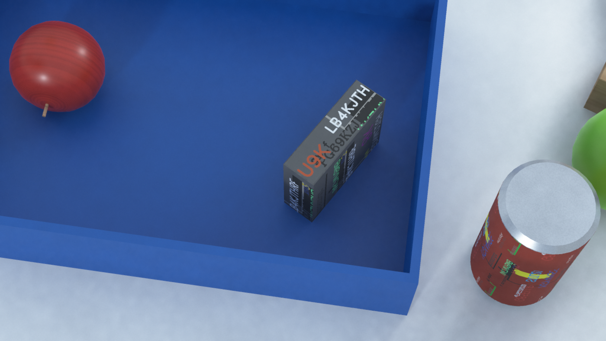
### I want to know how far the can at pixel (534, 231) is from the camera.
0.647 m

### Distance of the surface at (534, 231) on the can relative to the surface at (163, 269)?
0.264 m

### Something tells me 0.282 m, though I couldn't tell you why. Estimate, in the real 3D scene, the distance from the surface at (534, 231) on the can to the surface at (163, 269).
0.264 m

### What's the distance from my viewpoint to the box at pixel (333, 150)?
0.721 m

